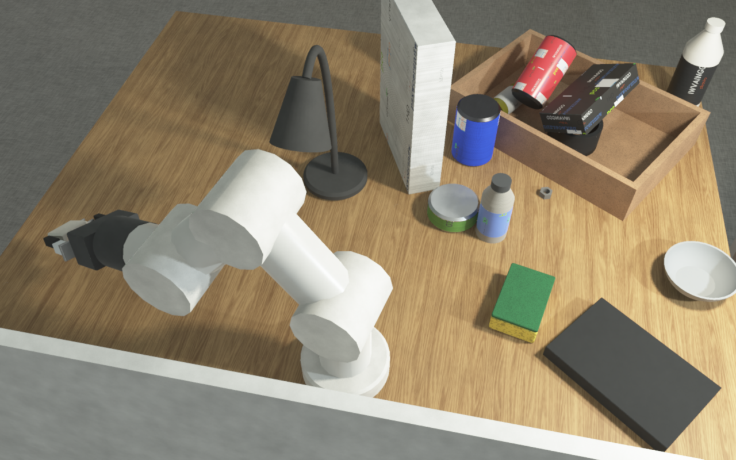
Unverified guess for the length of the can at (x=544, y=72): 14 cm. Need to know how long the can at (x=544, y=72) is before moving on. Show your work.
Depth ≈ 120.9 cm
Opposite edges: (523, 103), (564, 39)
Span in the image = sqrt((564 - 523)^2 + (103 - 39)^2) = 76 px
Focal length ≈ 670 px
Physical span = depth * span in the image / focal length = 120.9 * 76 / 670 = 13.7 cm
